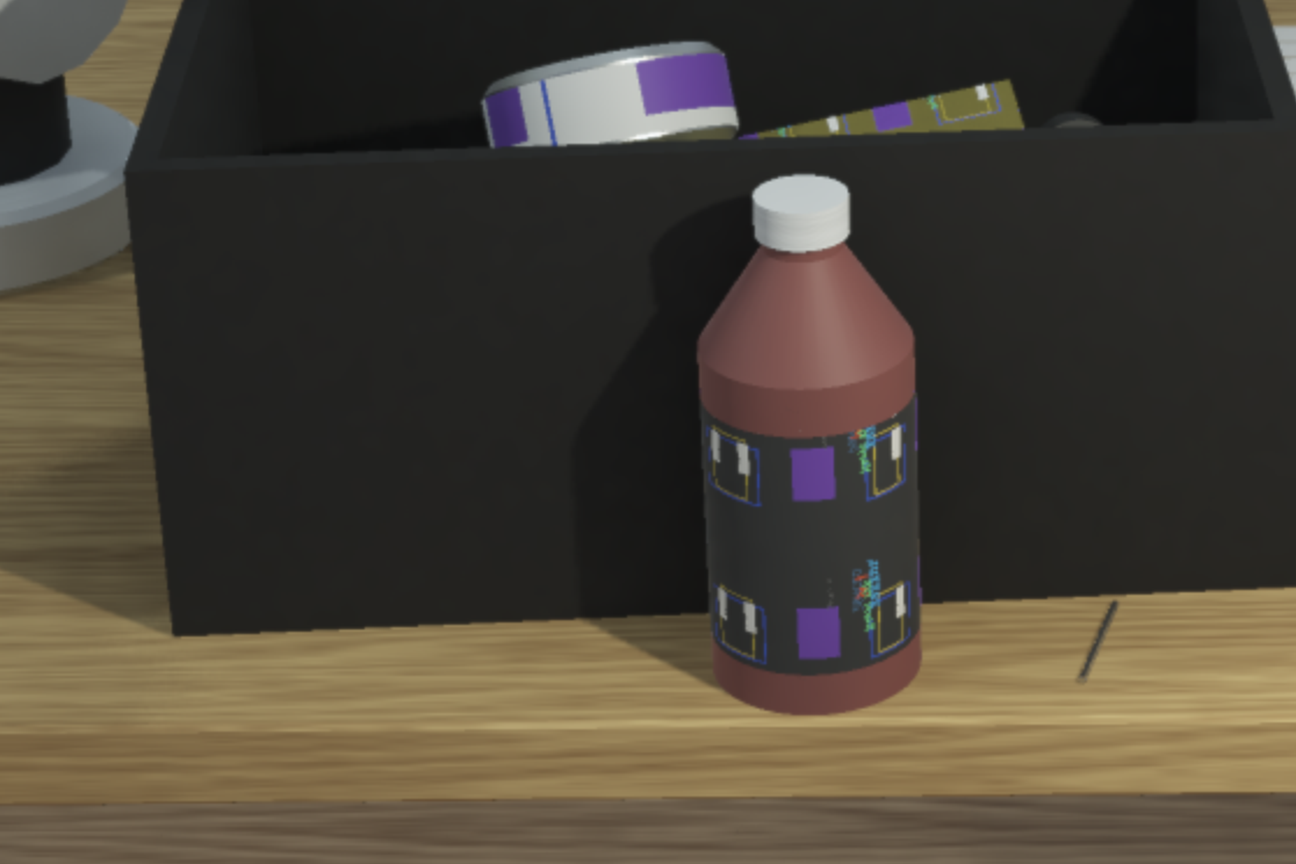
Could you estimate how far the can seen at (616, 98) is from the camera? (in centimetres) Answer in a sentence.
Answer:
The range from the camera to the can seen at (616, 98) is 138 cm.
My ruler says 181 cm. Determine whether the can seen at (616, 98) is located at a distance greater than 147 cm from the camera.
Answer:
Yep.
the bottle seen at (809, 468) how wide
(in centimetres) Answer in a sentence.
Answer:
The width across the bottle seen at (809, 468) works out to 9 cm.
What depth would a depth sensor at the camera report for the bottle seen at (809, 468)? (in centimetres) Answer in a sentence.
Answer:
In camera coordinates, the bottle seen at (809, 468) has a depth of 169 cm.
